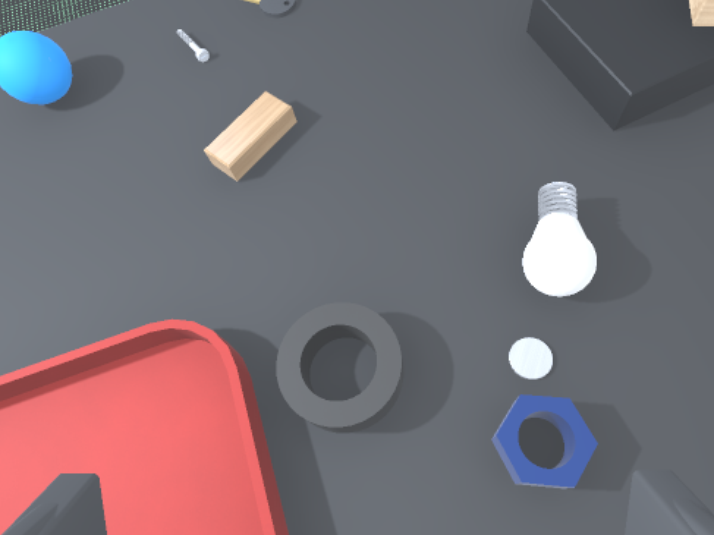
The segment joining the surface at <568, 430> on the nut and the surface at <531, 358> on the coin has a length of 3.4 cm.
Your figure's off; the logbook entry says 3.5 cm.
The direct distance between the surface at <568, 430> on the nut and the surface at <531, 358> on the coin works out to 3.5 cm.
